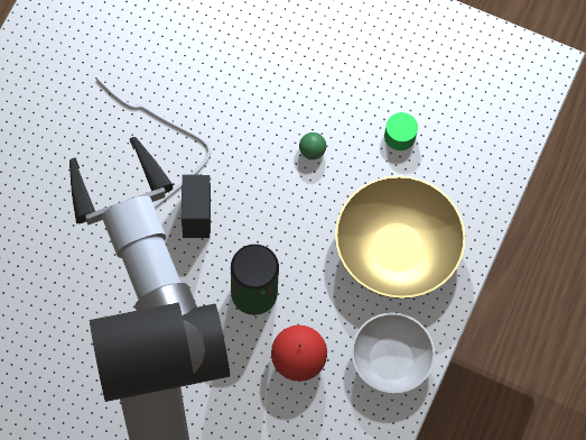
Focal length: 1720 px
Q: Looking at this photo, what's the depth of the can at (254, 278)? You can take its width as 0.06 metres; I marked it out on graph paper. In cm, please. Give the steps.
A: Actual size ≈ 6.0 cm (from the question)
Edges: (231, 279), (278, 279)
Size in pixels = 278 - 231 = 47 px
Distance = focal length × actual size / size in pixels = 1720 × 6.0 / 47 = 219.6 cm
